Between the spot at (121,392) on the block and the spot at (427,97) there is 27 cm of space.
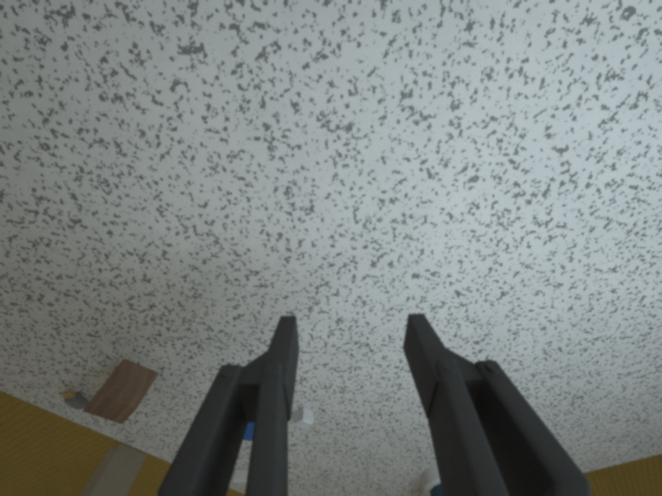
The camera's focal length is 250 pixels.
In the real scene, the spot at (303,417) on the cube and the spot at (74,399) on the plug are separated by 19.3 cm, point to point.
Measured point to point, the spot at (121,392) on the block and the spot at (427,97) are 27 cm apart.
